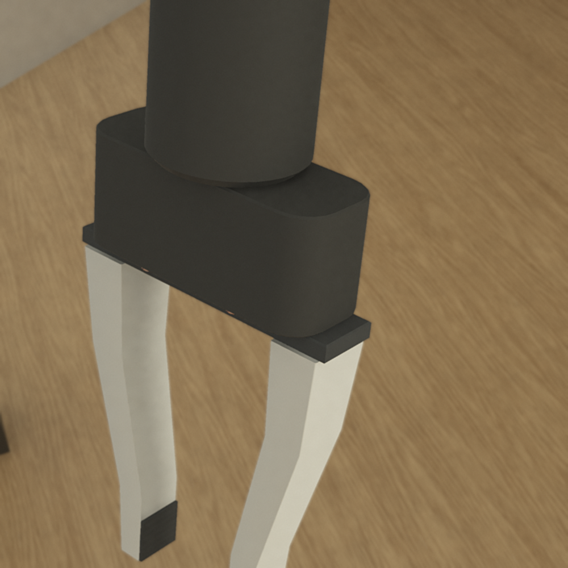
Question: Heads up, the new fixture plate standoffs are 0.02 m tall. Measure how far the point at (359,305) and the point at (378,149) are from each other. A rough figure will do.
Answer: approx. 0.53 m

